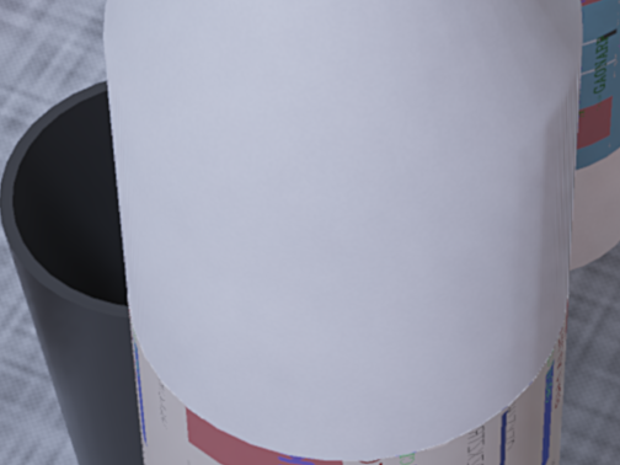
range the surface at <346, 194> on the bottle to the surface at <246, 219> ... 2.1 cm
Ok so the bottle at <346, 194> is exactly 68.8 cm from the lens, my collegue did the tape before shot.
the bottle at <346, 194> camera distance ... 68.8 cm
